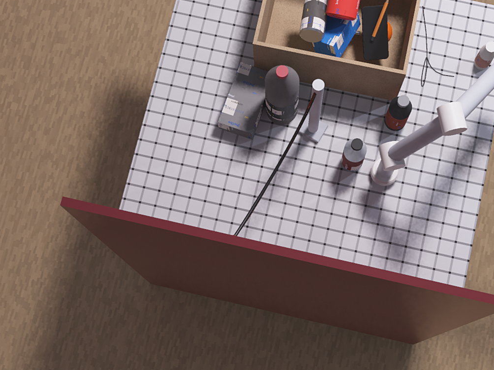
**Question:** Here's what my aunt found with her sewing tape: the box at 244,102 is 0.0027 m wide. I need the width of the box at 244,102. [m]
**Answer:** About 0.1 m, going by the photo. Is 0.0027 m a typo?

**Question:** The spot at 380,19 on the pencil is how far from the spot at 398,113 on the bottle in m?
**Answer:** 0.3 m

